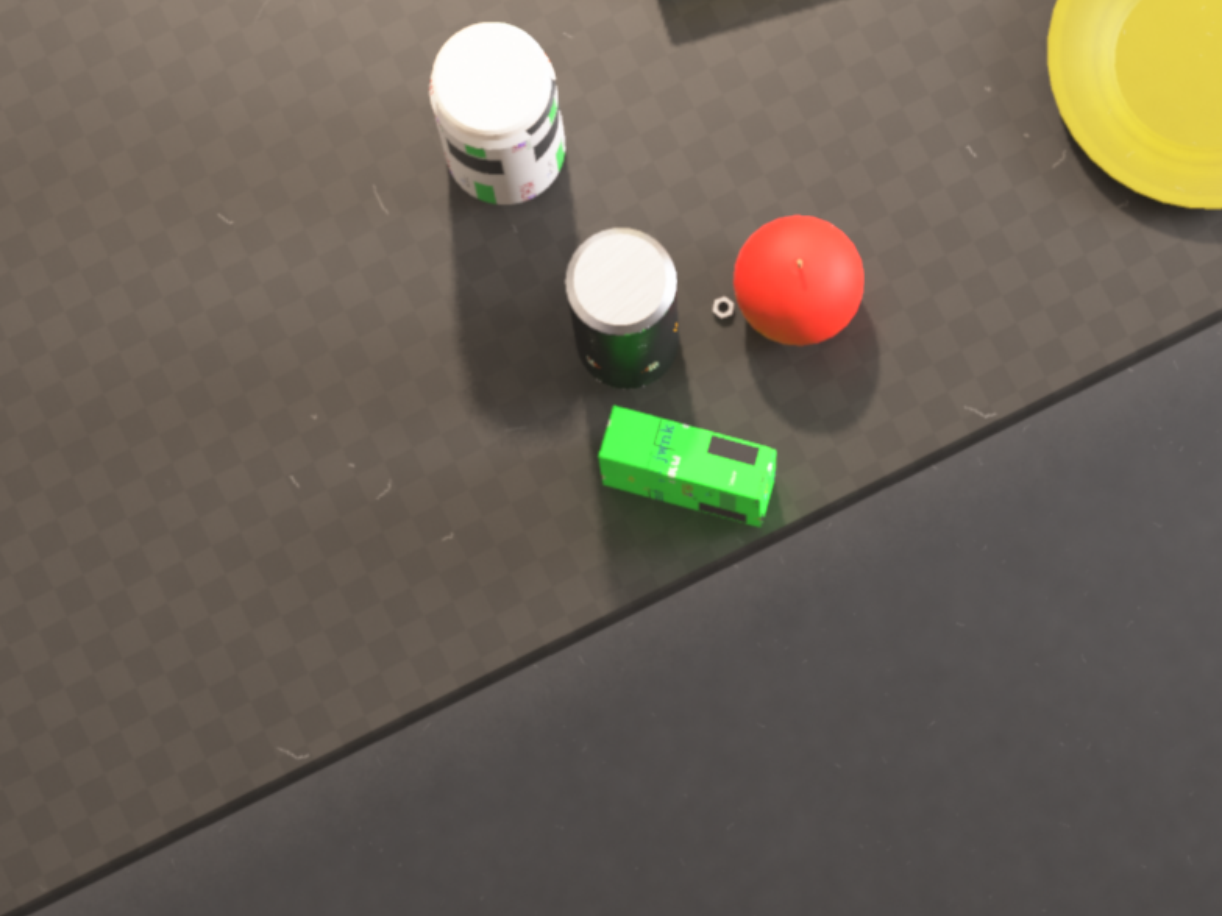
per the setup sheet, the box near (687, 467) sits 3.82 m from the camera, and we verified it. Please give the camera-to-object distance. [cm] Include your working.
Depth = 382.0 cm (from the question)
There's nothing to calculate: the depth is 382.0 cm.
